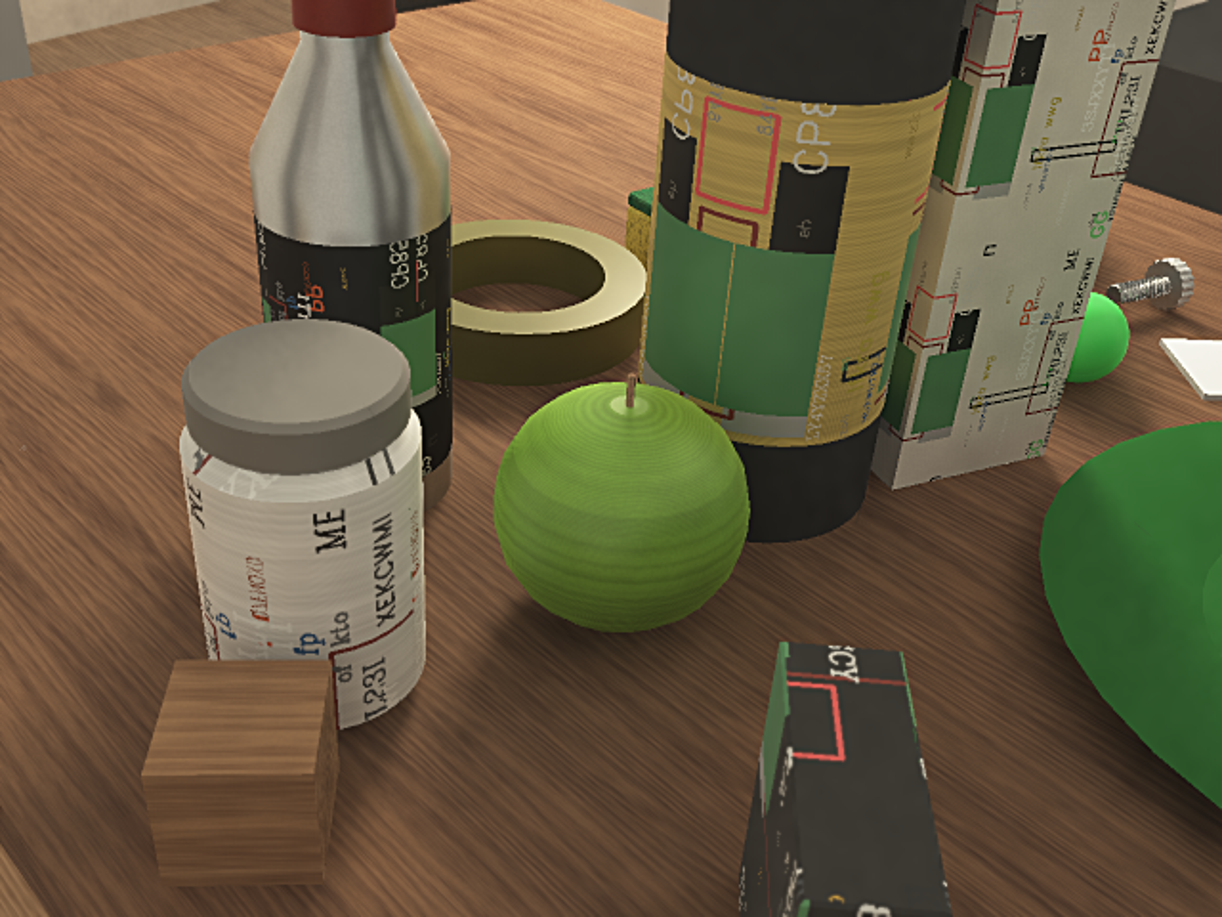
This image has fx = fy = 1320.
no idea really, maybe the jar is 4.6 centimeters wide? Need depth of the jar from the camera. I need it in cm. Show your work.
Actual size ≈ 5.9 cm
Edges: (191, 527), (422, 521)
Size in pixels = sqrt((422 - 191)^2 + (527 - 521)^2) = 231 px
Depth = focal length * actual size / size in pixels = 1320 * 5.9 / 231 = 33.7 cm
